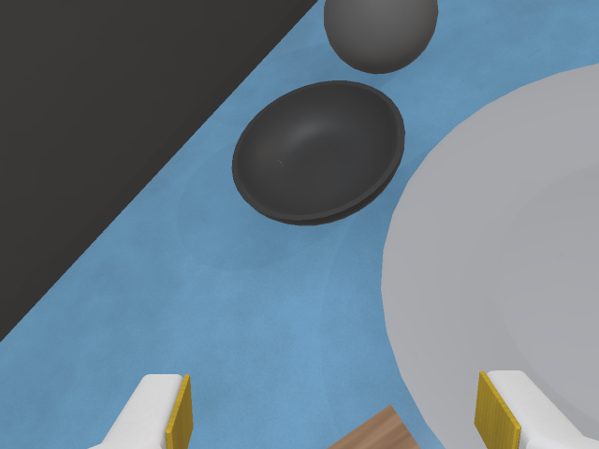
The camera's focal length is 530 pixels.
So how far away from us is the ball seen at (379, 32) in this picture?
about 11.3 inches
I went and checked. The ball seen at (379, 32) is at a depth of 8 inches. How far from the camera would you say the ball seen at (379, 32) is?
8 inches
